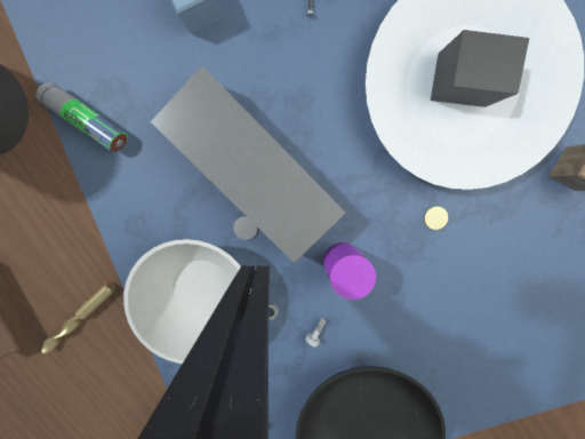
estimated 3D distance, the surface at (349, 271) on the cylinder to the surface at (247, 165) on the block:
10 cm
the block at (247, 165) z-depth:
20 cm
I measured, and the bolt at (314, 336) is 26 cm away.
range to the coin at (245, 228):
26 cm
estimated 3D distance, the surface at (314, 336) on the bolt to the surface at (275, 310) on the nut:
4 cm
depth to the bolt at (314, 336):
26 cm
